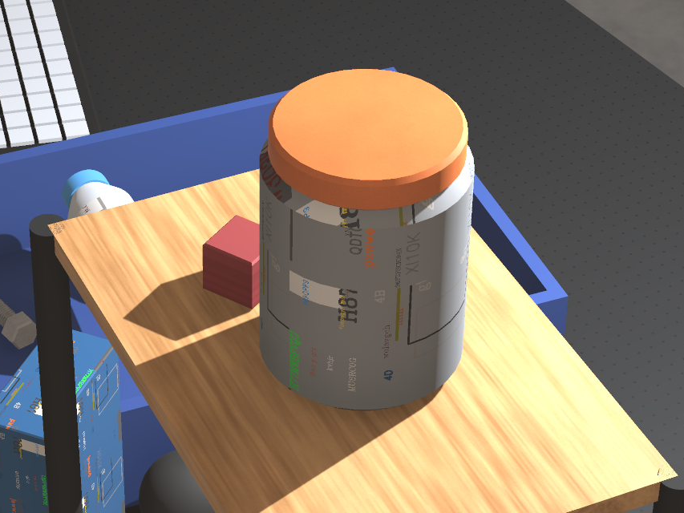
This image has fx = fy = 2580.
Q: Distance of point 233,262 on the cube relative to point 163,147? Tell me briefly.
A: Approximately 56.8 centimetres.
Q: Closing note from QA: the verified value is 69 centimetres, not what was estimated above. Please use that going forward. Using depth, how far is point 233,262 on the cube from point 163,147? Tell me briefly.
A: I get 69 centimetres.
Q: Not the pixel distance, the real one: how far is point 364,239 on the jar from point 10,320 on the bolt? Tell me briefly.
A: I get 75.5 centimetres.
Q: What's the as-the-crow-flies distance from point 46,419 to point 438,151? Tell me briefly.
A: It comes to 37.7 centimetres.
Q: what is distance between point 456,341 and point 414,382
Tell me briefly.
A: I get 3.3 centimetres.
